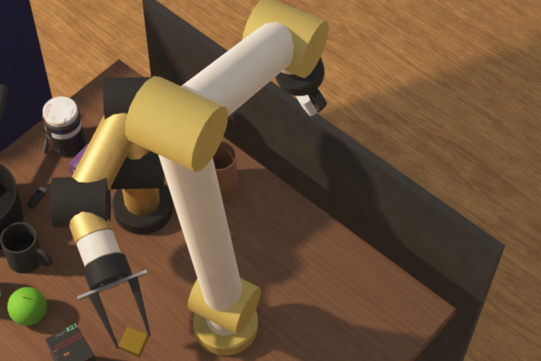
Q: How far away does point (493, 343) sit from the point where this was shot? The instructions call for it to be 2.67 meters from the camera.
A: 3.14 meters
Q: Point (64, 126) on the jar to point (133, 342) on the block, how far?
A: 0.52 meters
